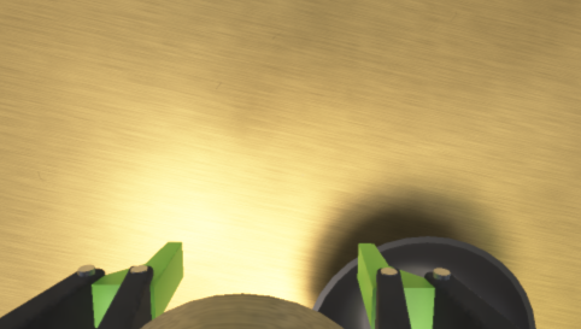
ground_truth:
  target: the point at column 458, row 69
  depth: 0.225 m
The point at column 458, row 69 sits 0.225 m from the camera.
